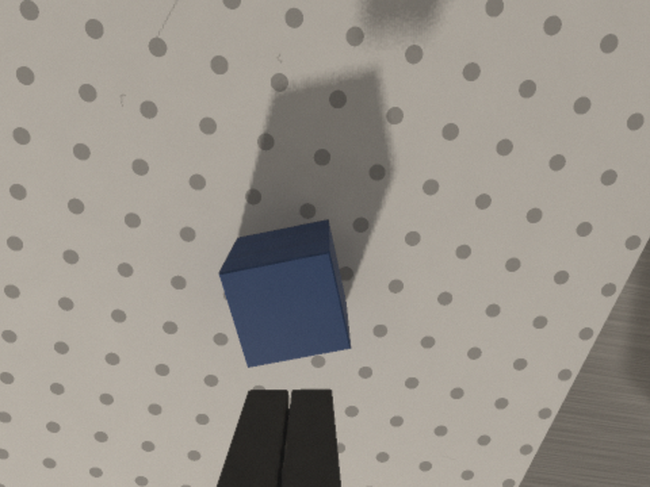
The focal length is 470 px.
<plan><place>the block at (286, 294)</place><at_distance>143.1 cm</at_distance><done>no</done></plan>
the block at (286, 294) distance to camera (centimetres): 13.8
